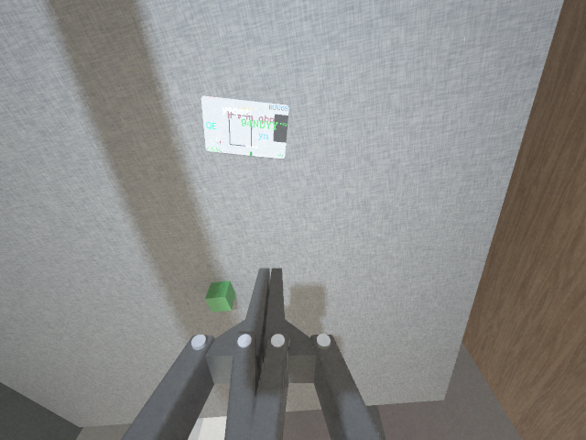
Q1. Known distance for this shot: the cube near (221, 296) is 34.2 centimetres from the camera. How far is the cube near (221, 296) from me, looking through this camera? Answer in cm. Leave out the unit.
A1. 34.2

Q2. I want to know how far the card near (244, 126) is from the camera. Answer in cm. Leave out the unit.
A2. 24.6

